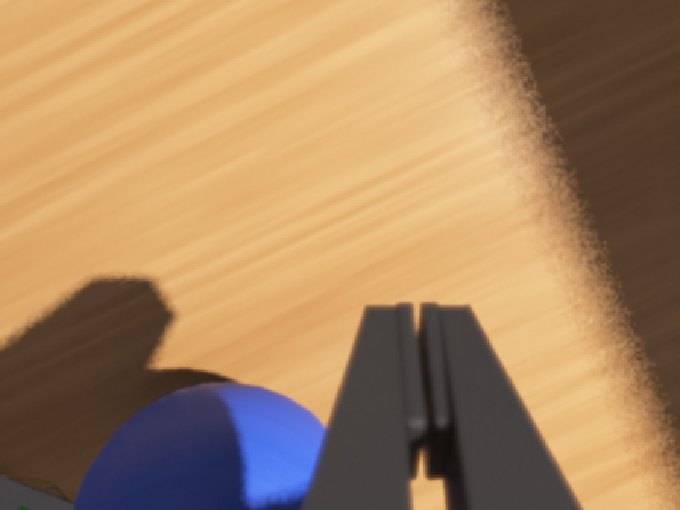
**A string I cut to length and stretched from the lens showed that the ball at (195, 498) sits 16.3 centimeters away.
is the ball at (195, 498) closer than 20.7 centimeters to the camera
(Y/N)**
Y

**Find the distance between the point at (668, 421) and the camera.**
~23.6 centimeters

